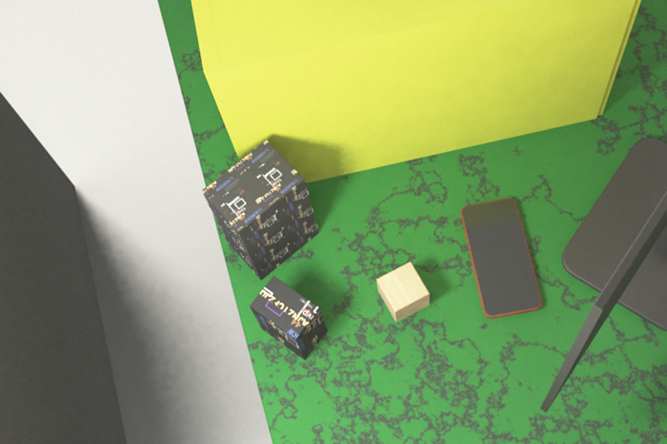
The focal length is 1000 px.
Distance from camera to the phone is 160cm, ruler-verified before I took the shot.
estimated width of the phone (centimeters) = 9
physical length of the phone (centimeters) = 20
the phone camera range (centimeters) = 160
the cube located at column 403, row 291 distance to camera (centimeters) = 154
